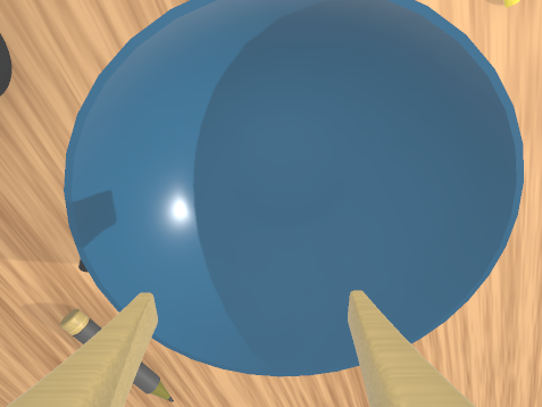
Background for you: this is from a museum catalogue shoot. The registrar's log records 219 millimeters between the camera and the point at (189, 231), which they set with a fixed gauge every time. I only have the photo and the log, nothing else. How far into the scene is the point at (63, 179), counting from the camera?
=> 224 millimeters
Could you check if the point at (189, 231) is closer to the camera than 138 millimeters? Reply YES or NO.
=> NO
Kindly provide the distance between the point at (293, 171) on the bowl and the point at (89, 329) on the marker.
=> 210 millimeters
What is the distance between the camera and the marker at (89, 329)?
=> 274 millimeters
